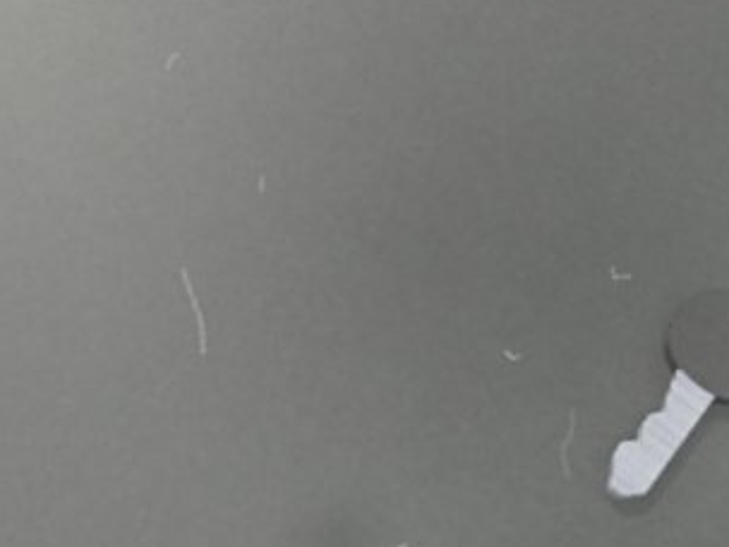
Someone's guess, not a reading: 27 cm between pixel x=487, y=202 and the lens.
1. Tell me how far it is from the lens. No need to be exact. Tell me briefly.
Somewhere near 25 cm.
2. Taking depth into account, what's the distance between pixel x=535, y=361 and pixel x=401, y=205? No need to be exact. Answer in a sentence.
I get 4 cm.
